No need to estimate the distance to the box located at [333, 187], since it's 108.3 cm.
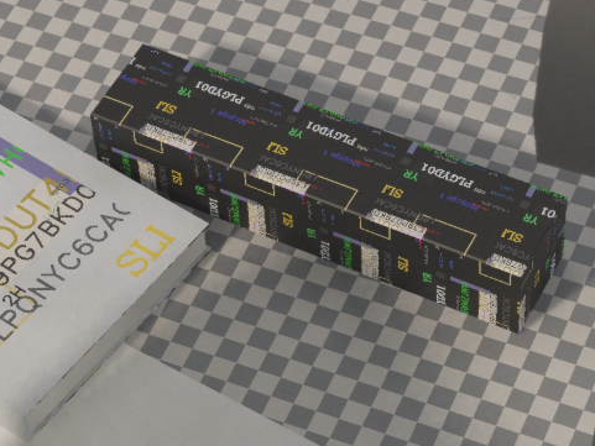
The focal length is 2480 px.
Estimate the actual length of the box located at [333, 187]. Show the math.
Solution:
Distance = 108.3 cm (given)
Edge pixels: (102, 96), (554, 270)
Size in the image = √((554 − 102)² + (270 − 96)²) = 484 px
Real size = distance × size in the image ÷ focal length = 108.3 × 484 ÷ 2480 = 21.1 cm
